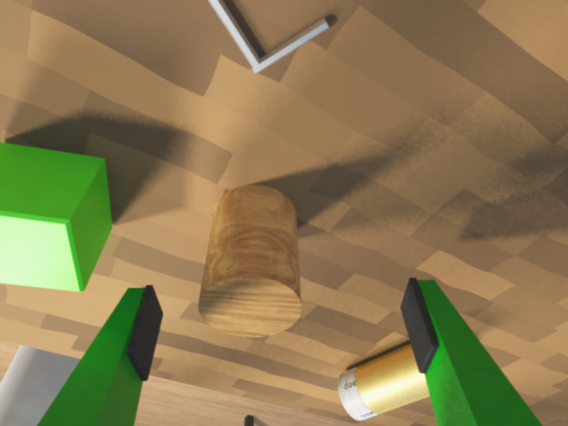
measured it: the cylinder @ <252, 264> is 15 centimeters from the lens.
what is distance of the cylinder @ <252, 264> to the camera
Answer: 15 centimeters
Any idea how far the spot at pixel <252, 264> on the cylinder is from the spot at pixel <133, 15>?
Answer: 9.8 centimeters
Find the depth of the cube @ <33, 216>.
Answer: 14.2 centimeters
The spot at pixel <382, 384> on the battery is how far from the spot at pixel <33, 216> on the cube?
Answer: 23.4 centimeters
